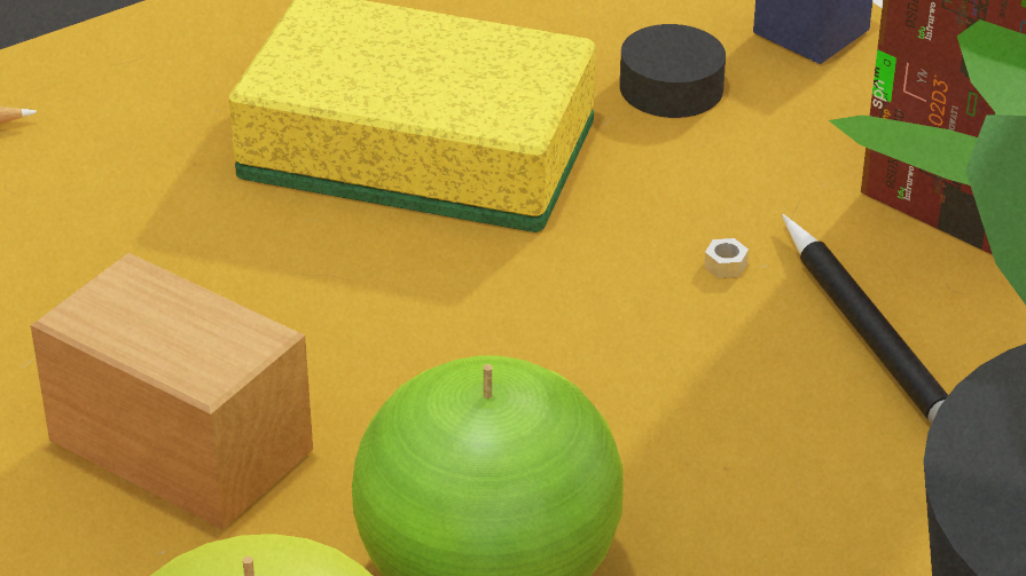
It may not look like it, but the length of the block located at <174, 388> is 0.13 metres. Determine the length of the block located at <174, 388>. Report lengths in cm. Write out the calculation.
True size = 13.0 cm (given)
No estimate is needed, so the answer is 13.0 cm.
